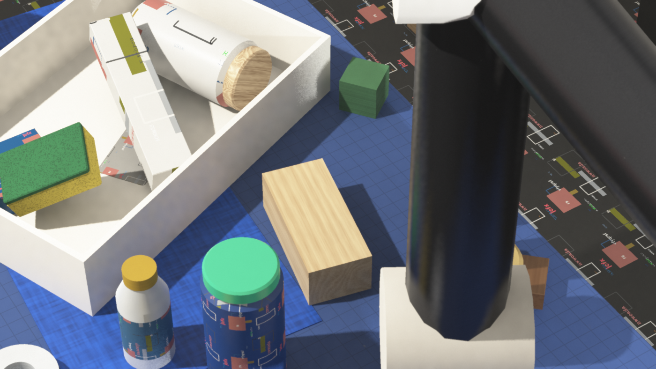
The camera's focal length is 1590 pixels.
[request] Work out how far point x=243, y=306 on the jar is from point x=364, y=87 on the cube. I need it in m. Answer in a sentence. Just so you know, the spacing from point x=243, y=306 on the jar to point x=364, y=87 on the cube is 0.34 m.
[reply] It's 0.34 m.
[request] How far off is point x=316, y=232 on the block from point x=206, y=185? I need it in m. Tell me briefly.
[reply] 0.12 m
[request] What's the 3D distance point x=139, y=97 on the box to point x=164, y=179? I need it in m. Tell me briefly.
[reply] 0.08 m
